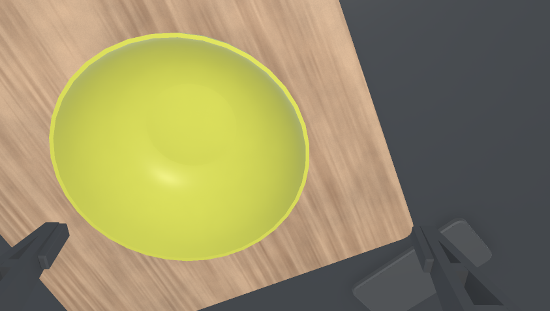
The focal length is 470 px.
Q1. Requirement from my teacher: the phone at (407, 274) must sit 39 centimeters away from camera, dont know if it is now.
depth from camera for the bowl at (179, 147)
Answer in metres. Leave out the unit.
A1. 0.425

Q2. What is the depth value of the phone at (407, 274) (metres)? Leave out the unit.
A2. 0.506

